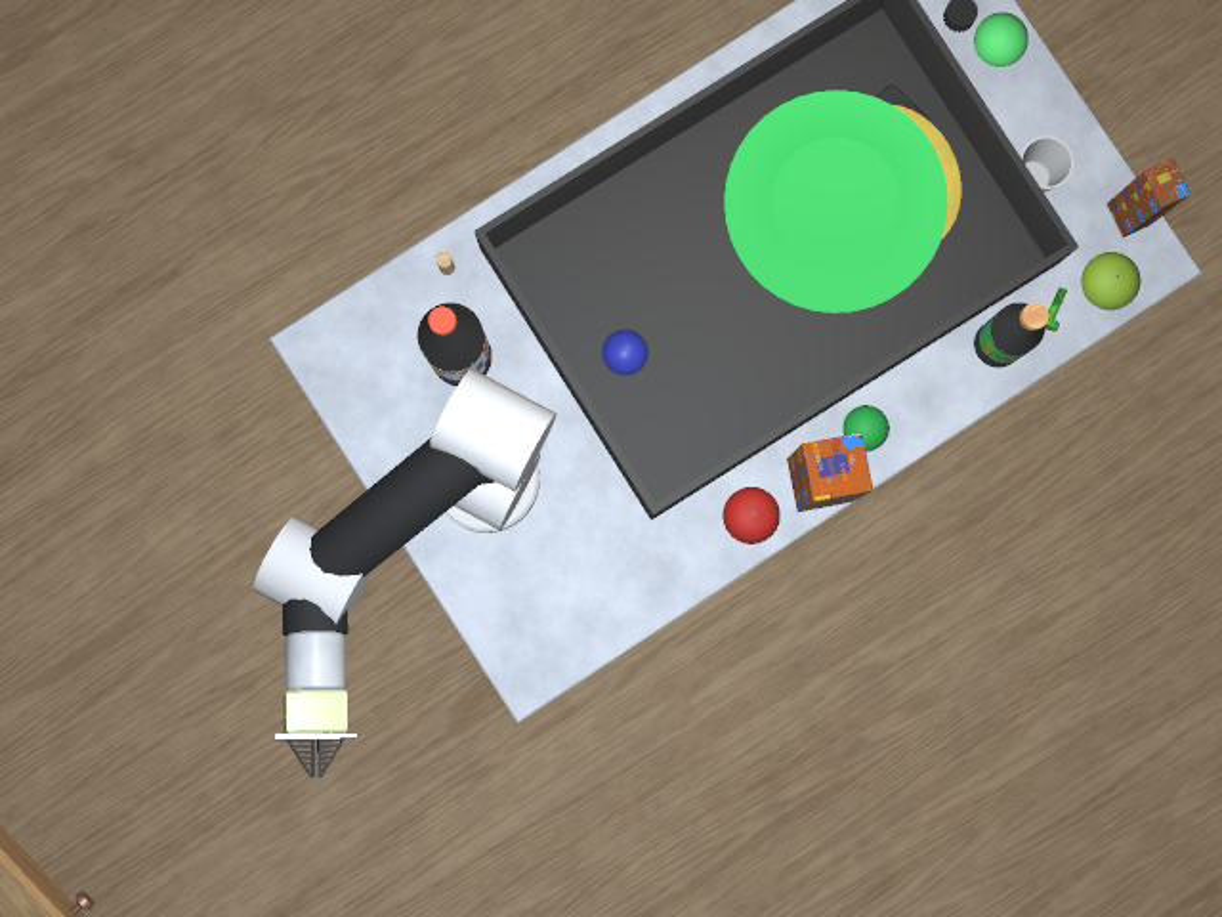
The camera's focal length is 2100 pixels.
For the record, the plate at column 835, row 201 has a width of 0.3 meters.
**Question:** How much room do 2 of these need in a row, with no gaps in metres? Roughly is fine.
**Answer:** 0.6 meters.

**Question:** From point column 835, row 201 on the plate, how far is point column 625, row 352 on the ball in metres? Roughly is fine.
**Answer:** Around 0.4 meters.

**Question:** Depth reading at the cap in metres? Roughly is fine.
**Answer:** Around 3 meters.

